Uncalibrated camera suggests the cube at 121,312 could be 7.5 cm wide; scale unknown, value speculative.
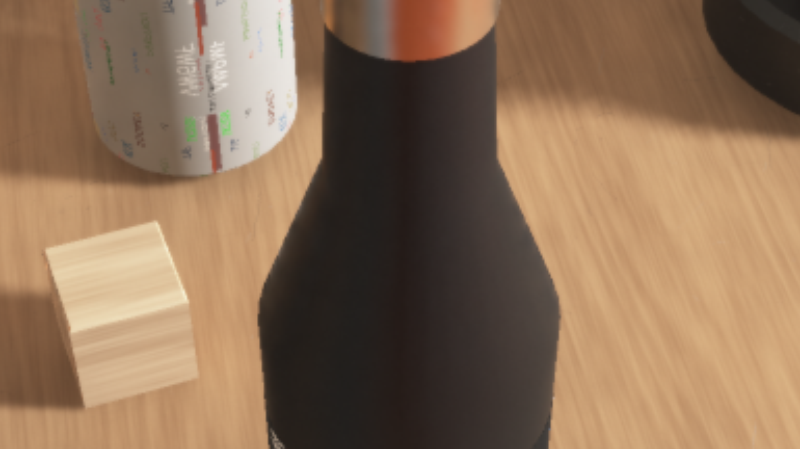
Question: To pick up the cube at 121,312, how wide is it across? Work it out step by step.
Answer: Distance: about 50.4 cm
Endpoints: (62, 329), (186, 295)
Size in pixels = sqrt((186 - 62)^2 + (329 - 295)^2) = 129 px
Focal length: about 1830 px
Real size = distance * size in pixels / focal length = 50.4 * 129 / 1830 = 3.6 cm
